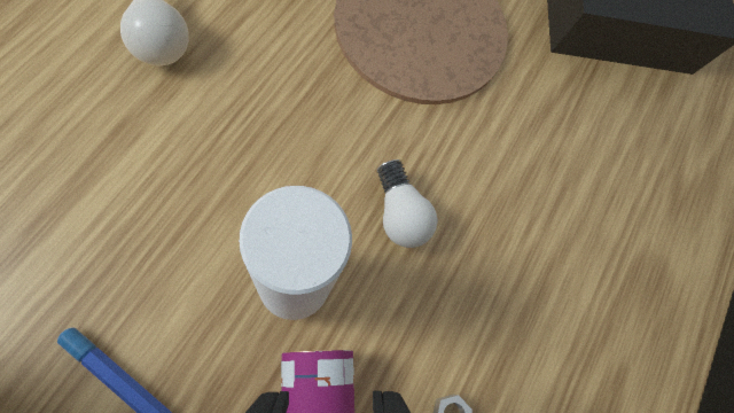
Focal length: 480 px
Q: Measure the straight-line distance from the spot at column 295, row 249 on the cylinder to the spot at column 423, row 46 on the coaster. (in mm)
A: 153
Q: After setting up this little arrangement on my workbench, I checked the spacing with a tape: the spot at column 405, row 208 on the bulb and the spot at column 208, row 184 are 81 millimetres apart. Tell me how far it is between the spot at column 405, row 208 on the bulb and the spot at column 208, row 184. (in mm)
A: 81
